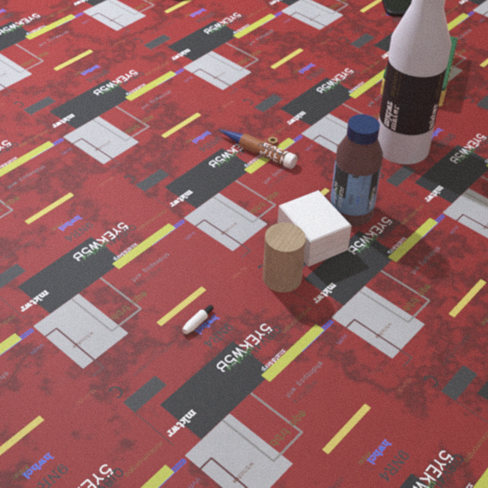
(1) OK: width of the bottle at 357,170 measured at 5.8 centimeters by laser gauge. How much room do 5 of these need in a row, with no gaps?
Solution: 29 centimeters
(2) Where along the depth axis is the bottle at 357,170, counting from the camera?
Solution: around 112.5 centimeters
